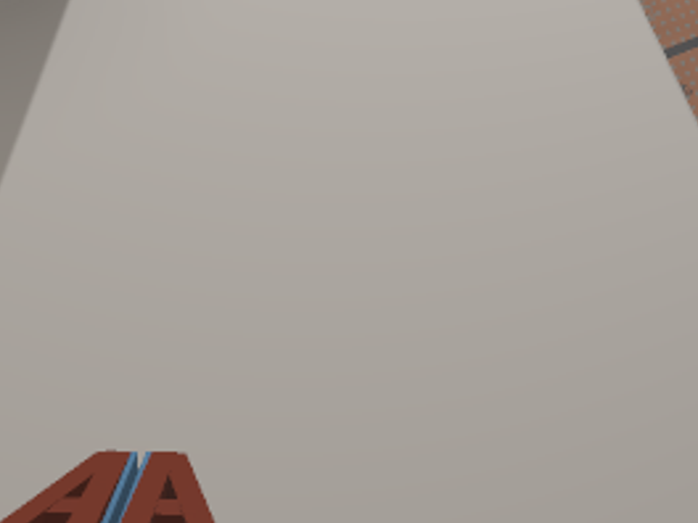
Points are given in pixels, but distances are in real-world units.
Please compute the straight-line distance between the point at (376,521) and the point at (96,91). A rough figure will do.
5 inches
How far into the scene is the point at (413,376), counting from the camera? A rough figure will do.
10 inches
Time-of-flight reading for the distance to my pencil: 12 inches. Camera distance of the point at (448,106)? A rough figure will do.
11 inches
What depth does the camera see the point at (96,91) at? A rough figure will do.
10 inches
